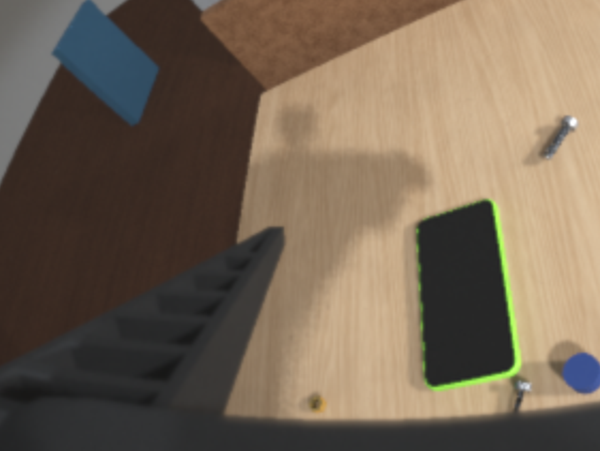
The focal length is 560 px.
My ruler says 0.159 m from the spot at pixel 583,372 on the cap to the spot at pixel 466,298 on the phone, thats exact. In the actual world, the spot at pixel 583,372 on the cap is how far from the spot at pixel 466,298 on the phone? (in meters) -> 0.159 m
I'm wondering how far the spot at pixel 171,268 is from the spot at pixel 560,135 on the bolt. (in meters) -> approximately 2.825 m
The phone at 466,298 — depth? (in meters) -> approximately 0.568 m
